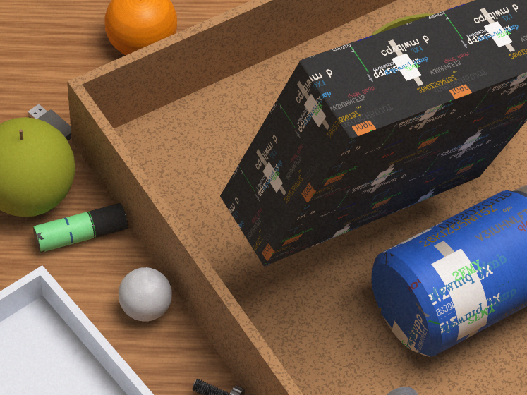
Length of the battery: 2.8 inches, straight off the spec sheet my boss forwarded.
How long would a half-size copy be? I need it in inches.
1.4 inches

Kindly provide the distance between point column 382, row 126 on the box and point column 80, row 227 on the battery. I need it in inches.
12.1 inches

